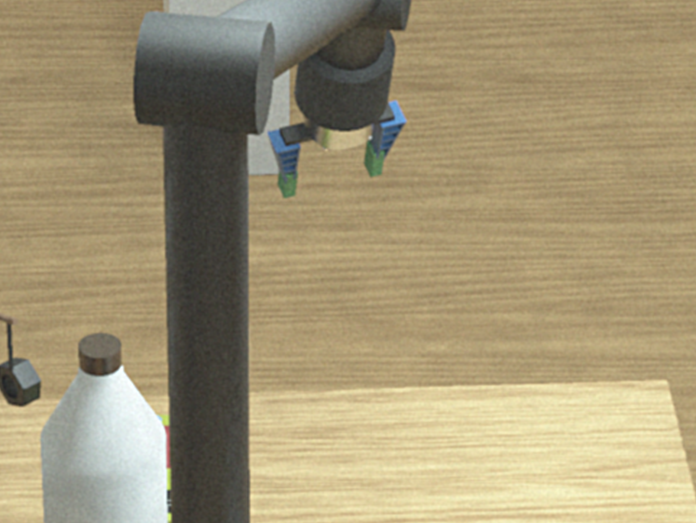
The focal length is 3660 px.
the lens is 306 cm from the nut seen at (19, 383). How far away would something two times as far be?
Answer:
612 cm
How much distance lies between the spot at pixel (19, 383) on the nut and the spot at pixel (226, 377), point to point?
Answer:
51 cm
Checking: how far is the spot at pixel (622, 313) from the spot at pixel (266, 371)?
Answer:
49 cm
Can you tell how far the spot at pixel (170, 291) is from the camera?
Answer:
256 cm
